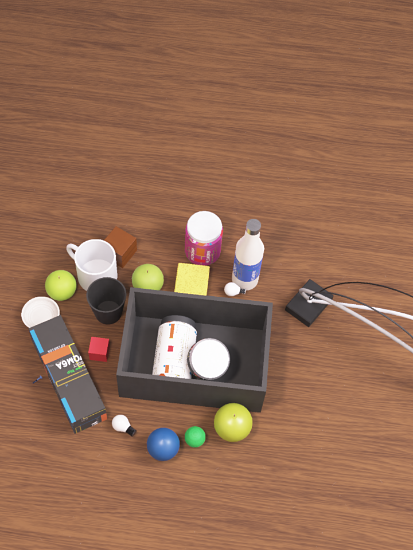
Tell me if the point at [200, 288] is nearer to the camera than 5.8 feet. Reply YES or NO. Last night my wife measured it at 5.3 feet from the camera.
YES
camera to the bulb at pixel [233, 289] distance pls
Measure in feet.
5.3 feet
